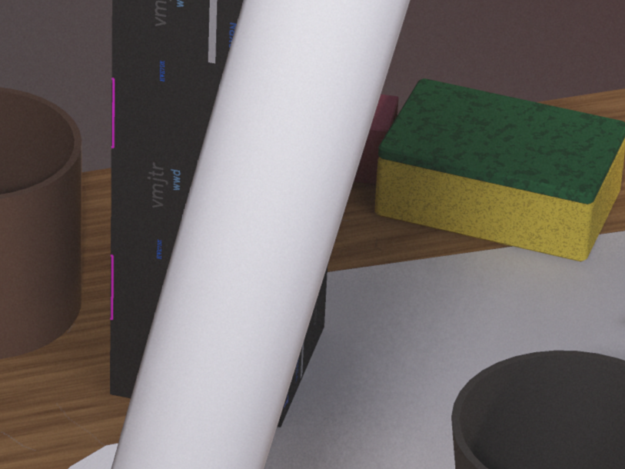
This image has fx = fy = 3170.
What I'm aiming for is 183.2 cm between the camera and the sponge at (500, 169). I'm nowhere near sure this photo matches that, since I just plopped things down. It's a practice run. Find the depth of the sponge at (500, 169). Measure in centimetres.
136.9 centimeters
